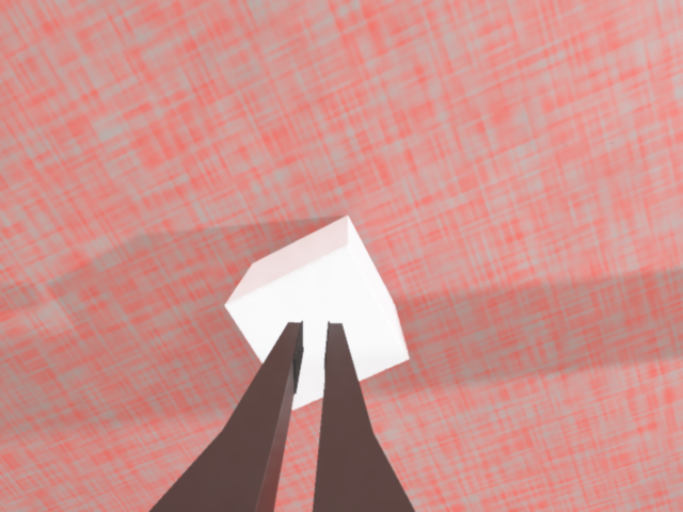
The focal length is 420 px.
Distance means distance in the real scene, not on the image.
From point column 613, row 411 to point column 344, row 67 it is 10 inches.
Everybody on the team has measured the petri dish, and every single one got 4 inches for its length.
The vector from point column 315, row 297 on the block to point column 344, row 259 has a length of 0.8 inches.
